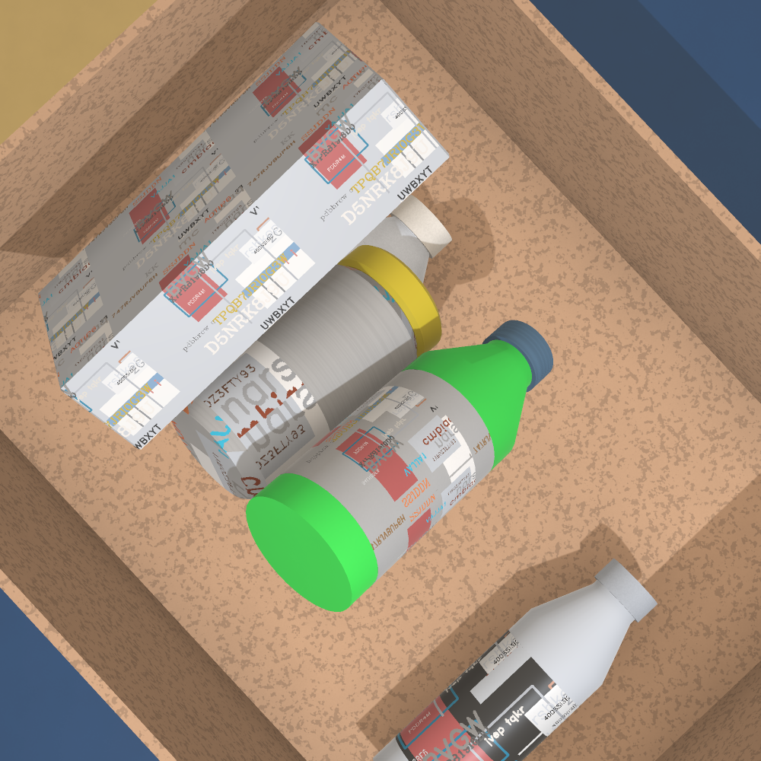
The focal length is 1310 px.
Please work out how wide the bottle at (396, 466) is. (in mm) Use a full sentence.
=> The true width of the bottle at (396, 466) is 55 mm.
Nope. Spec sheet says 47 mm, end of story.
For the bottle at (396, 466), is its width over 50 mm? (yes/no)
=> No.
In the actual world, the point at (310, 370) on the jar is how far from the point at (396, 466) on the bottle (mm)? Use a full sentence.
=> A string stretched from the point at (310, 370) on the jar to the point at (396, 466) on the bottle would measure 49 mm.
